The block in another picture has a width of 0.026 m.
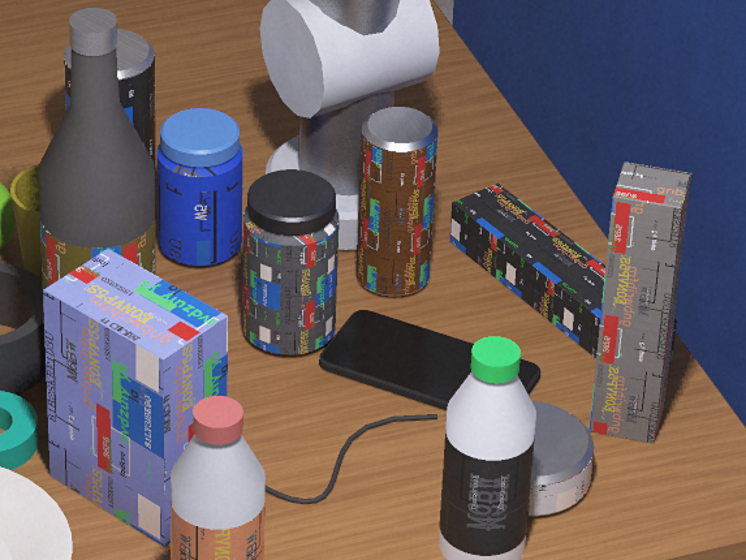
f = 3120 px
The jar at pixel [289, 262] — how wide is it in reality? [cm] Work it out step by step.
Distance from the camera ≈ 213.6 cm
Edges: (244, 261), (336, 263)
Size in the image = sqrt((336 - 244)^2 + (263 - 261)^2) = 92 px
True size = distance from the camera * size in the image / focal length = 213.6 * 92 / 3120 = 6.3 cm
